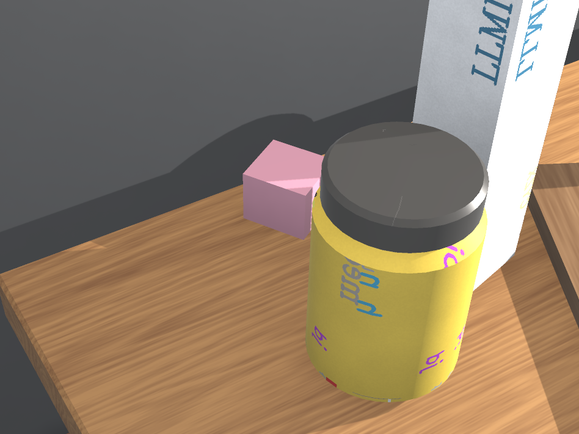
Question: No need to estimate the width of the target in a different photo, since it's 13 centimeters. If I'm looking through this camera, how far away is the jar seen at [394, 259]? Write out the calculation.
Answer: True size ≈ 5.9 cm
Edge pixels: (310, 257), (478, 266)
Apparent size = √((478 − 310)² + (266 − 257)²) = 168 px
Focal length ≈ 950 px
Depth = focal length × true size / apparent size = 950 × 5.9 / 168 = 33.4 cm
